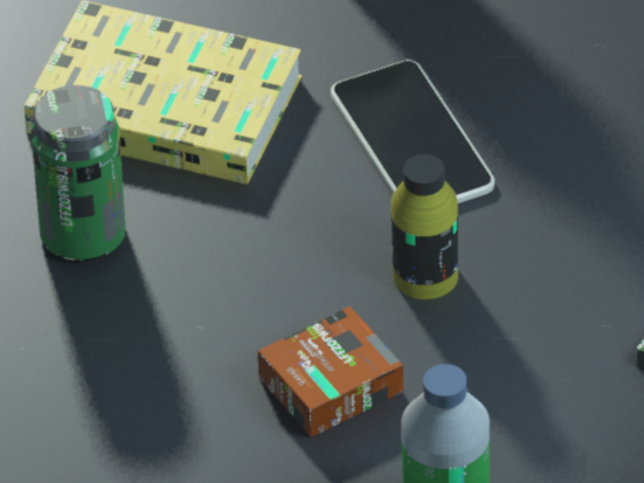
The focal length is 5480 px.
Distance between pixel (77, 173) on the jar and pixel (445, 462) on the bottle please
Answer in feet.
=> ~1.3 feet
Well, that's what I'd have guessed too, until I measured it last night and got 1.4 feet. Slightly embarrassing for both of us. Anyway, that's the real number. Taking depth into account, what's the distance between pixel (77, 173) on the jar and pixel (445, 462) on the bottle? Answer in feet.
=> 1.4 feet
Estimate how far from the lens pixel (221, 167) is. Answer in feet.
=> ~14.9 feet
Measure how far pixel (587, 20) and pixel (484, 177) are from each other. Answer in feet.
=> ~0.7 feet
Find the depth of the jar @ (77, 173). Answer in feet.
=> ~14.4 feet
